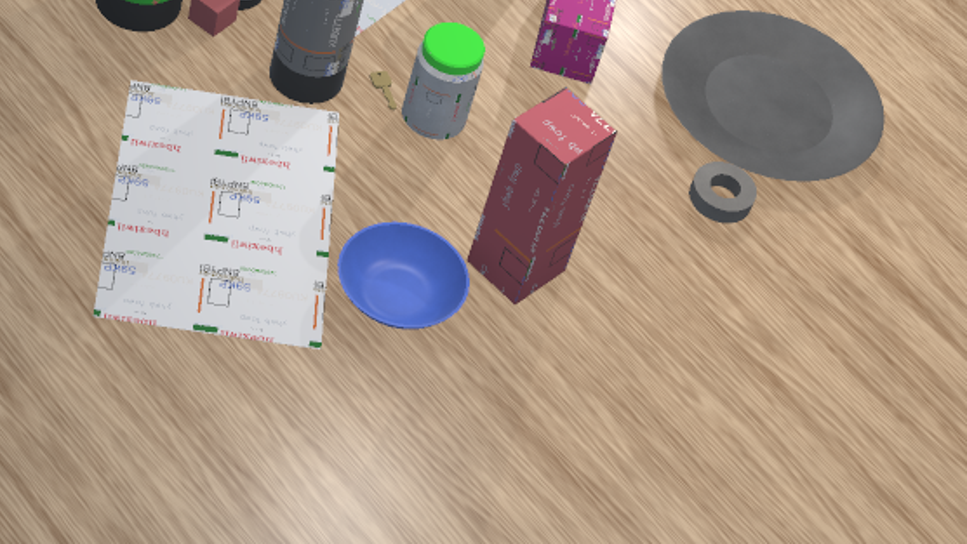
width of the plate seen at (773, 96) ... 24 centimetres
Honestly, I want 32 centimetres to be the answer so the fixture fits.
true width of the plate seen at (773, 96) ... 24 centimetres
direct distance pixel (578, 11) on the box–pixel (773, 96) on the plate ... 24 centimetres
